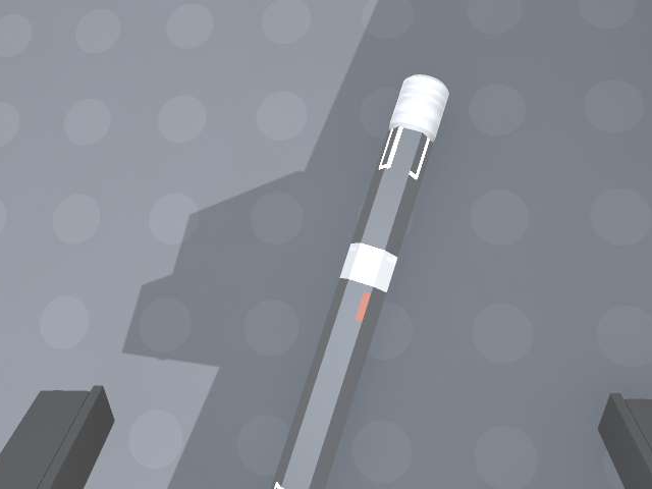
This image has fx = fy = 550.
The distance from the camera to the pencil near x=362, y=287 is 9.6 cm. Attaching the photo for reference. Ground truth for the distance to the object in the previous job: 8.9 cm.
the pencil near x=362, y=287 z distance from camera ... 9.6 cm.
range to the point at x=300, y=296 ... 10.6 cm.
